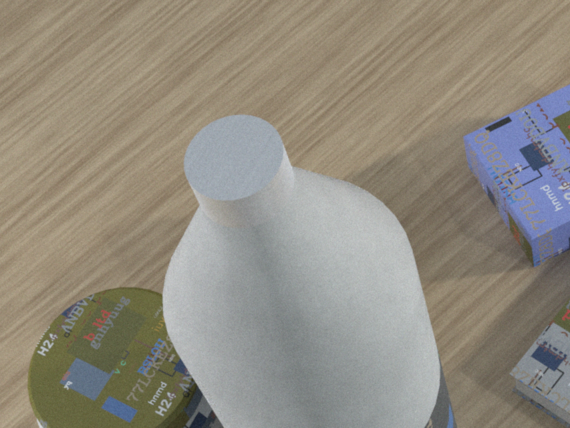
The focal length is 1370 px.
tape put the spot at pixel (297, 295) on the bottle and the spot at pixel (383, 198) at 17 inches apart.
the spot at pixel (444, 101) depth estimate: 40 inches.
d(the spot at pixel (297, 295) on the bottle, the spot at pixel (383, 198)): 17 inches.
